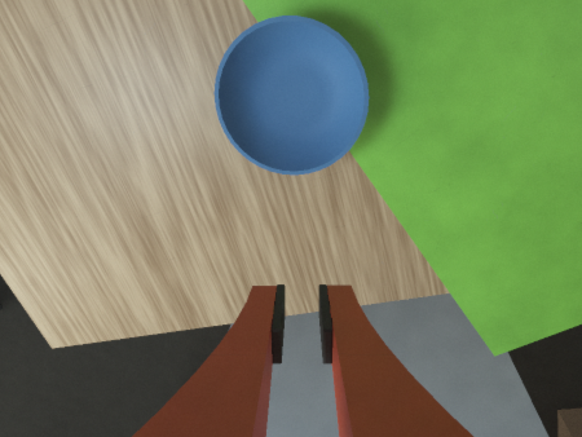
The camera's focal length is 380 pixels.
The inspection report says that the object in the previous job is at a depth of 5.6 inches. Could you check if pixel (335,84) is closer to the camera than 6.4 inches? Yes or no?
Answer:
No.
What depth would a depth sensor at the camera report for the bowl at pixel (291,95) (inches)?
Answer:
About 10.5 inches.
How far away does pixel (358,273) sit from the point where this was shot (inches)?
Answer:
About 13.2 inches.
